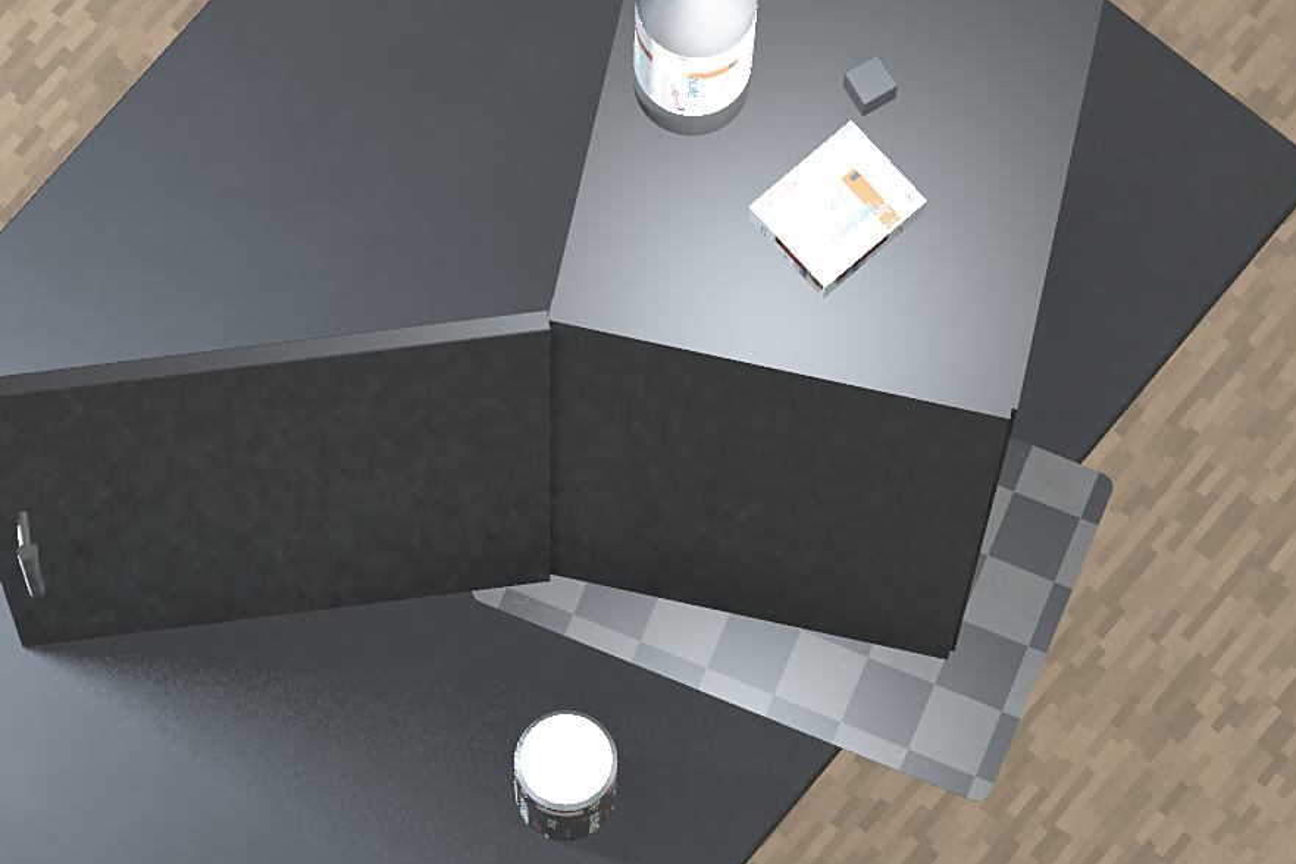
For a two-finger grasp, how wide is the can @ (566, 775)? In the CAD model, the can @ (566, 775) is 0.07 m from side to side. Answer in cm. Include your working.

Physical span = 7.0 cm (given)
So the width is 7.0 cm.
